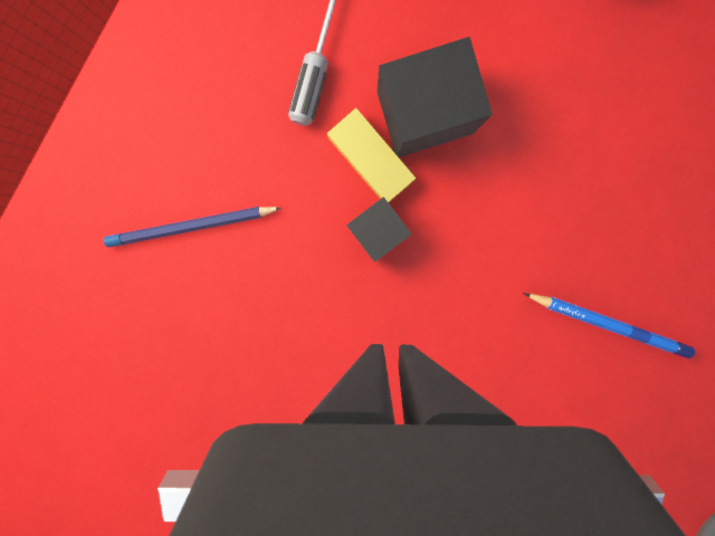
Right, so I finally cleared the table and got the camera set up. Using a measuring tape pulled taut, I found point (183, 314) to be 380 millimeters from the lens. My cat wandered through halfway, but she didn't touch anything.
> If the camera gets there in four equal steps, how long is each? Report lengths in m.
0.095 m
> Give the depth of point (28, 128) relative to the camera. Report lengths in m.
0.766 m
